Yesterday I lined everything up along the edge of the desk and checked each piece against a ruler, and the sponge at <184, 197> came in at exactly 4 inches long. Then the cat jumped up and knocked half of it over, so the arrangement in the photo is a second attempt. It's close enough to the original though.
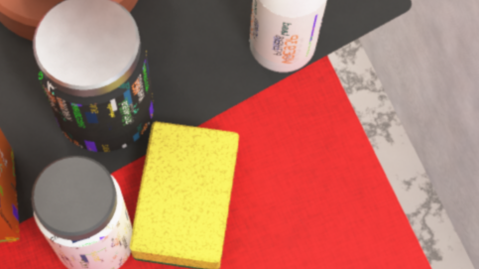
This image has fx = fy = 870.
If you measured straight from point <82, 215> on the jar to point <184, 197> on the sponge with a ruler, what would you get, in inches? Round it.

4 inches

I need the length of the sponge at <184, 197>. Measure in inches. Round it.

4 inches

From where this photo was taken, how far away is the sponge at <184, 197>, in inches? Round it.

25 inches

